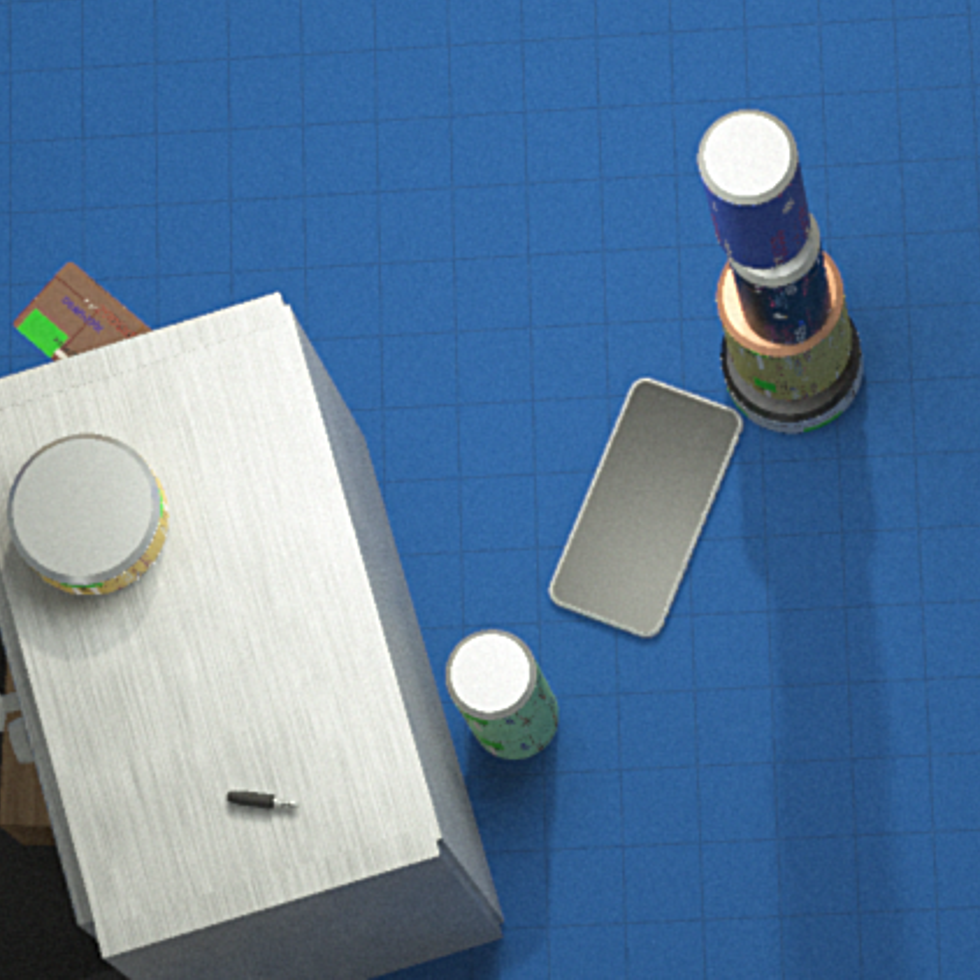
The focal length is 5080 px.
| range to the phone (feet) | 10.1 |
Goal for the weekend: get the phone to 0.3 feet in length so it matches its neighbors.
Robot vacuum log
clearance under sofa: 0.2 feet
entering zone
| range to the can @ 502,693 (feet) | 9.6 |
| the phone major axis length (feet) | 0.5 |
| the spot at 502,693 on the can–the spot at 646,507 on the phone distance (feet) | 0.7 |
